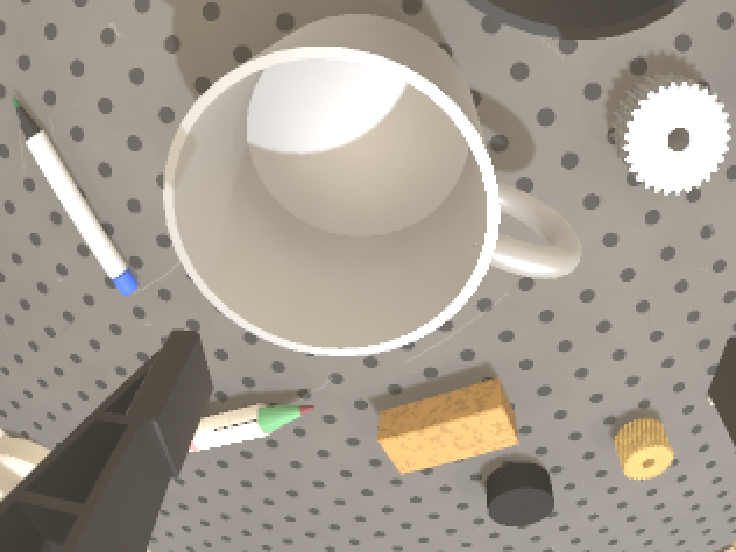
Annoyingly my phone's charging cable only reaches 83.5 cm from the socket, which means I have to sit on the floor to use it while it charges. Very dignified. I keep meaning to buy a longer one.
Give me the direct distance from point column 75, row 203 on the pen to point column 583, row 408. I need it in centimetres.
26.6 cm

